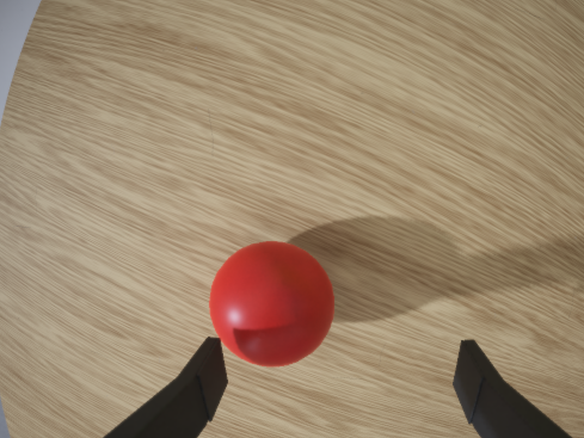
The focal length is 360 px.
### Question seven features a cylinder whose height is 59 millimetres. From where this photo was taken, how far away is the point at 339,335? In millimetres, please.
I'd estimate 189 millimetres.

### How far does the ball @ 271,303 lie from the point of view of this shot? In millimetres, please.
About 130 millimetres from the camera.

